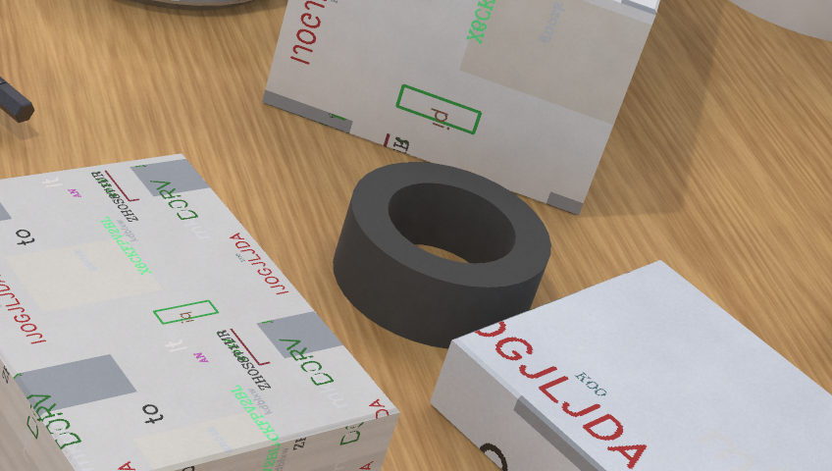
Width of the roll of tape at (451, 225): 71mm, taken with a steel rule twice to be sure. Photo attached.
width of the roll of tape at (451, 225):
71mm
